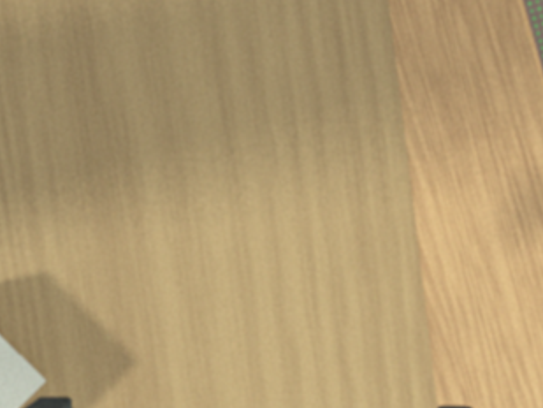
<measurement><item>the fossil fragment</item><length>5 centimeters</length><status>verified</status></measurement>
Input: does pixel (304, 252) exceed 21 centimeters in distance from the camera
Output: Yes.
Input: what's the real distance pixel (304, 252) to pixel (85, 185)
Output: 8 centimeters.
